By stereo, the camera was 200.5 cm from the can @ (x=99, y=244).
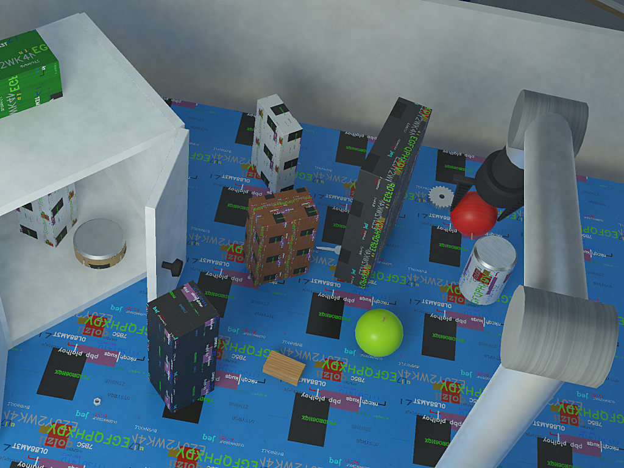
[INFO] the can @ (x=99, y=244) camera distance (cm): 200.5
